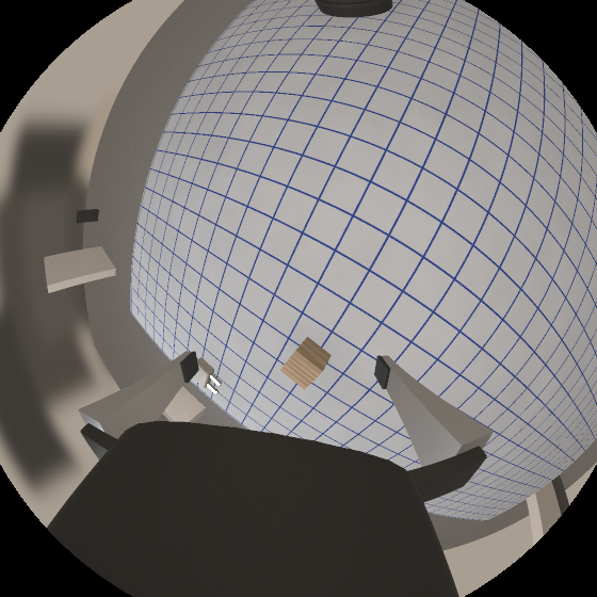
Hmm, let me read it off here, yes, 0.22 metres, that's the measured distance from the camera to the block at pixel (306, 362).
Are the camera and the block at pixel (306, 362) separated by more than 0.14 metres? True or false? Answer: True.
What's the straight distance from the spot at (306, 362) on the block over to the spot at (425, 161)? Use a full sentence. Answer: The 3D distance between the spot at (306, 362) on the block and the spot at (425, 161) comes to 0.25 metres.
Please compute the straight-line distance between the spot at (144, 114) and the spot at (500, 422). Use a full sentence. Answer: Taking depth into account, the spot at (144, 114) and the spot at (500, 422) are 3.85 metres apart.
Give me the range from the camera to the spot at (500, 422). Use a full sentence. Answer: The spot at (500, 422) is at a depth of 0.17 metres.
